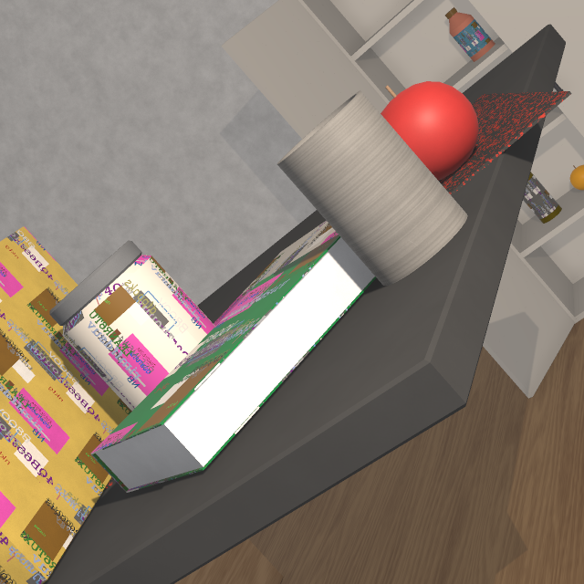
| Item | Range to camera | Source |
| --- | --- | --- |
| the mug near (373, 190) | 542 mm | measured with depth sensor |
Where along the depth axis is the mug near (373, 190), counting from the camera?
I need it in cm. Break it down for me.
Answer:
Depth ≈ 54.2 cm (given)
No estimate is needed, so the answer is 54.2 cm.
